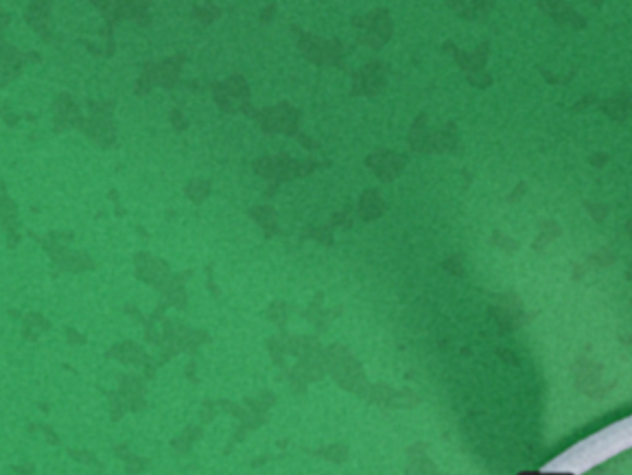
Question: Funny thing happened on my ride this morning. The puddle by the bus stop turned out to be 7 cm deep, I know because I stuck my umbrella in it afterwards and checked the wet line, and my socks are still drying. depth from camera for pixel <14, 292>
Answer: 17.6 cm

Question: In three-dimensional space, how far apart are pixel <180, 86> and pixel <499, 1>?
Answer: 5 cm

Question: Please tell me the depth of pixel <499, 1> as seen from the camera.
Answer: 14.2 cm

